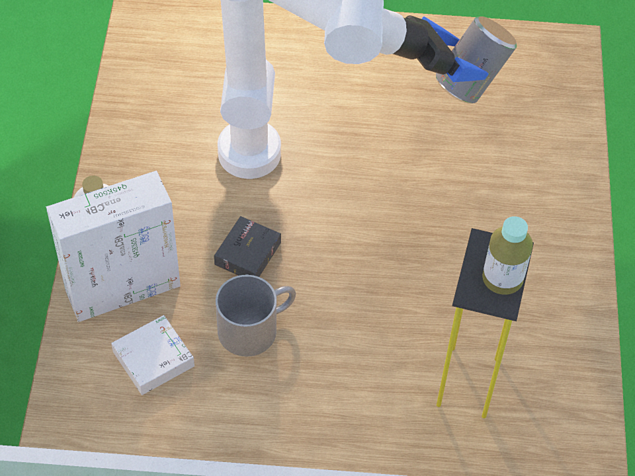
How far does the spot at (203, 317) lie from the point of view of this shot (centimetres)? approx. 207 centimetres
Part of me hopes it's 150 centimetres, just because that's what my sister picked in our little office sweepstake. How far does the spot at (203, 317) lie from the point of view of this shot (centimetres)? approx. 207 centimetres
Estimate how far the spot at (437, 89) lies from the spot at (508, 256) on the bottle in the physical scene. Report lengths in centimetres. approx. 70 centimetres
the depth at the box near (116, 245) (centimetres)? approx. 195 centimetres
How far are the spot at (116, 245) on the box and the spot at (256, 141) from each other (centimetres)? approx. 34 centimetres
